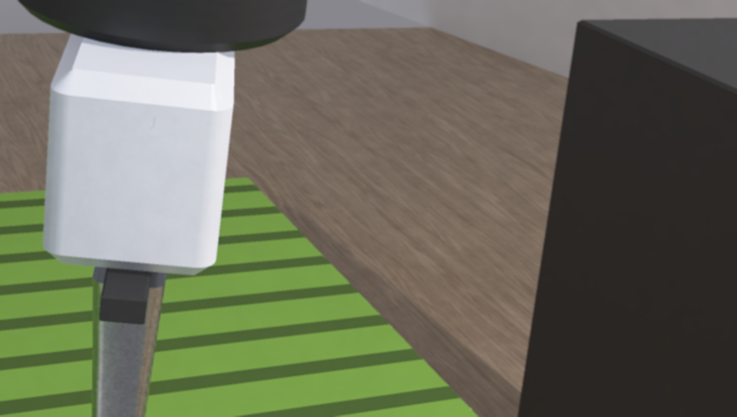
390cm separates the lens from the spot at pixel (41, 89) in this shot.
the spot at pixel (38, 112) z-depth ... 369cm
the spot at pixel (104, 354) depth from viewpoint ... 28.3cm
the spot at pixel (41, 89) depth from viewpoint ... 390cm
